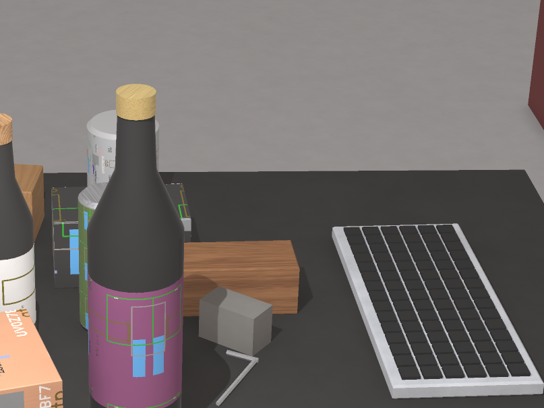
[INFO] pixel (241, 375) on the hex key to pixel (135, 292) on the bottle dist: 0.21 m
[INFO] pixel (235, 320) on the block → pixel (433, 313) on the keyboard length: 0.19 m
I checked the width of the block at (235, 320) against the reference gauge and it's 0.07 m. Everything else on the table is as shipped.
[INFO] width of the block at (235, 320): 0.07 m
